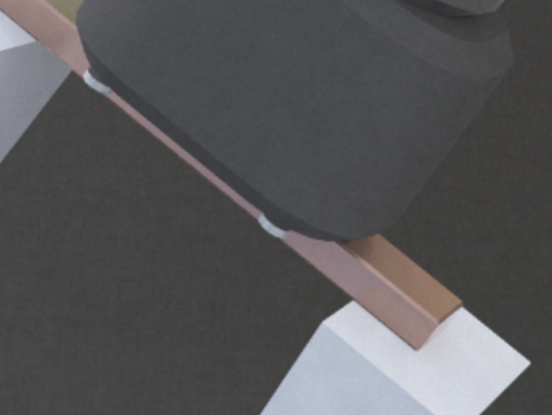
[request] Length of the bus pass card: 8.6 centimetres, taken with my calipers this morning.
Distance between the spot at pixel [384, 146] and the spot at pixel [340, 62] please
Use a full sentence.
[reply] Going straight from the spot at pixel [384, 146] to the spot at pixel [340, 62] covers 1.4 centimetres.
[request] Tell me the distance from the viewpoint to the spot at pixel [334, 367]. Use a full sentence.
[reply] Measured from the camera, the spot at pixel [334, 367] is 32.7 centimetres away.
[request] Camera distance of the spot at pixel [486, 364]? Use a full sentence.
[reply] Along the camera's viewing axis, the spot at pixel [486, 364] is 34.7 centimetres out.
